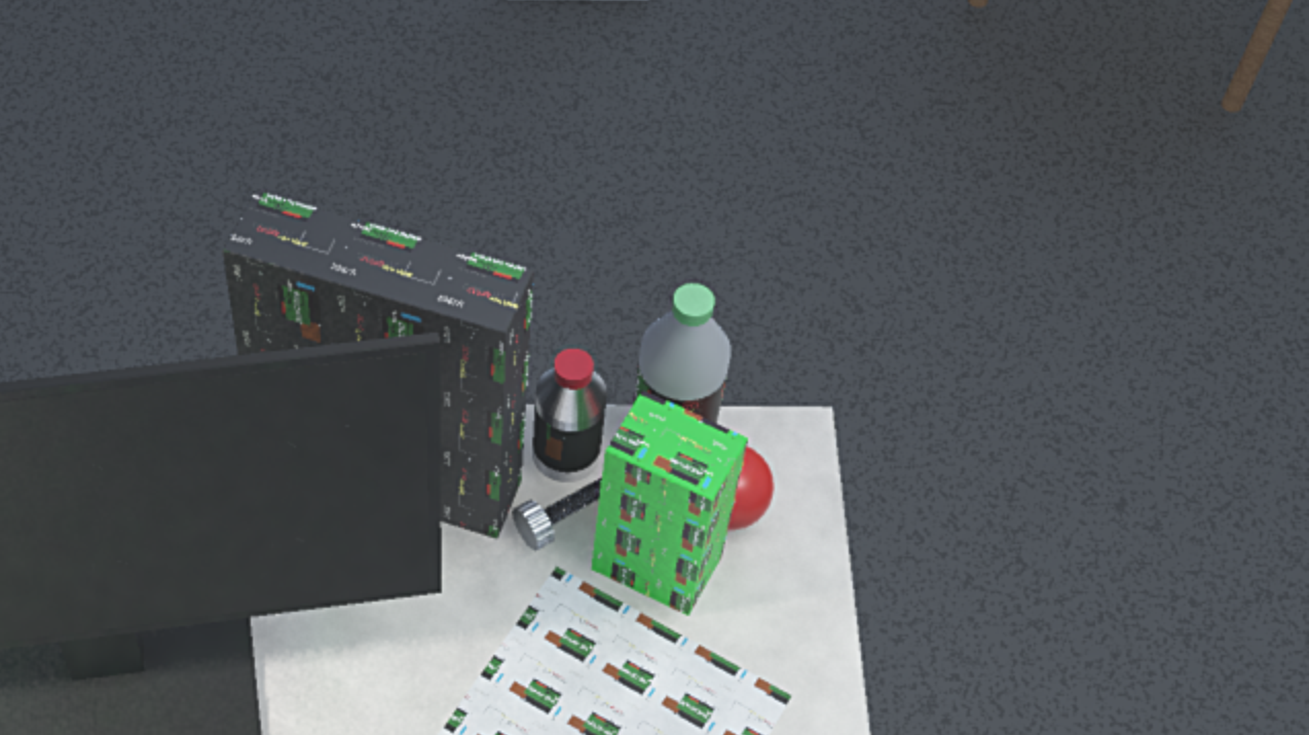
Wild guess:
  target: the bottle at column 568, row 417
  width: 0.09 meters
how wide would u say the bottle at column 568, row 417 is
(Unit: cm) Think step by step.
Depth ≈ 157.6 cm
Opposite edges: (534, 413), (604, 418)
Size in the image = √((604 - 534)² + (418 - 413)²) = 70 px
Focal length ≈ 2020 px
Actual size = depth × size in the image / focal length = 157.6 × 70 / 2020 = 5.5 cm
